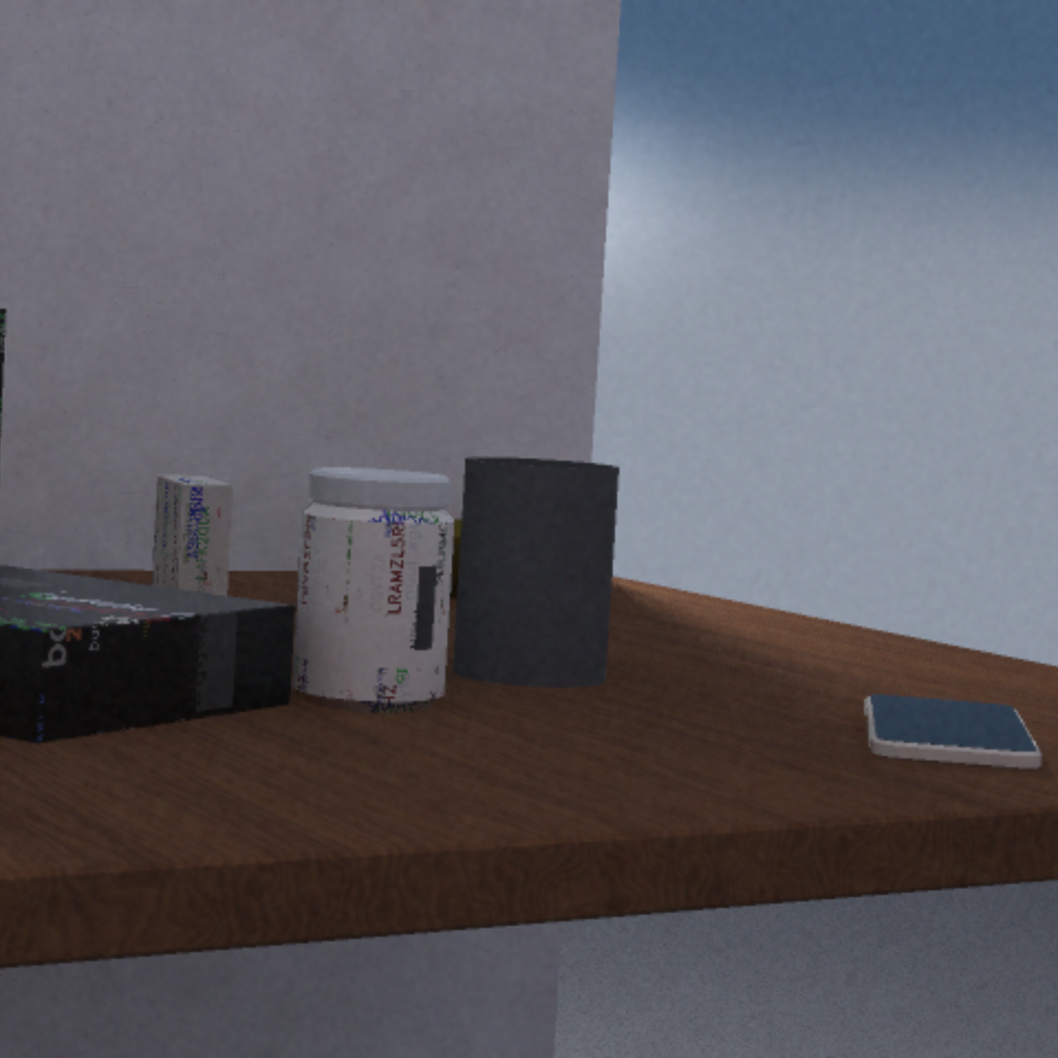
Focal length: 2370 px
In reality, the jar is 6.9 cm wide.
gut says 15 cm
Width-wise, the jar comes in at 6.9 cm.
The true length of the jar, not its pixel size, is 10.8 cm.
